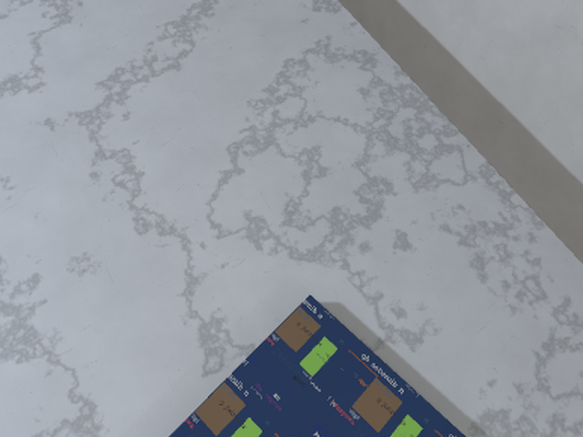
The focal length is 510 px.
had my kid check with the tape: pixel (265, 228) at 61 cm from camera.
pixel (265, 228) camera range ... 61 cm
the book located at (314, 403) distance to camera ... 49 cm
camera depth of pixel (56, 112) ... 68 cm
